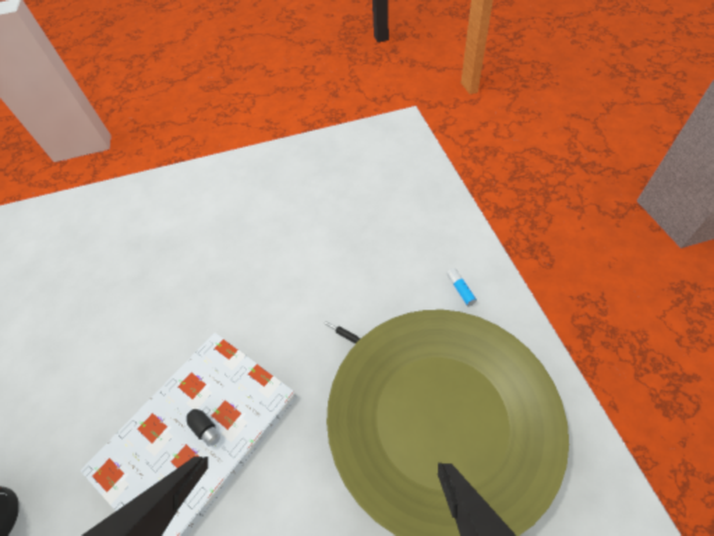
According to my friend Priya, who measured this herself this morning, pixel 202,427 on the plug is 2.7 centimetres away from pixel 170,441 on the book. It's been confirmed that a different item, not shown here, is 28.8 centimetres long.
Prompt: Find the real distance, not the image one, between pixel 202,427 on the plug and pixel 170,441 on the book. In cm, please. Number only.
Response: 2.7

